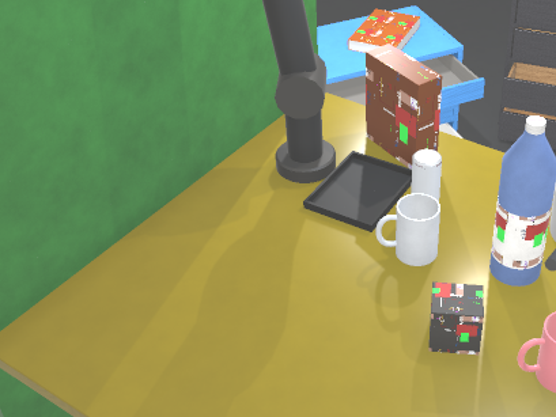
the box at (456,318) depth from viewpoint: 1.27 meters.
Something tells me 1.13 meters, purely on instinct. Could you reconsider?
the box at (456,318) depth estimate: 1.27 meters.
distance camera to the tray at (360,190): 1.66 meters.
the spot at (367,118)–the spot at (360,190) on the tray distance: 0.19 meters.
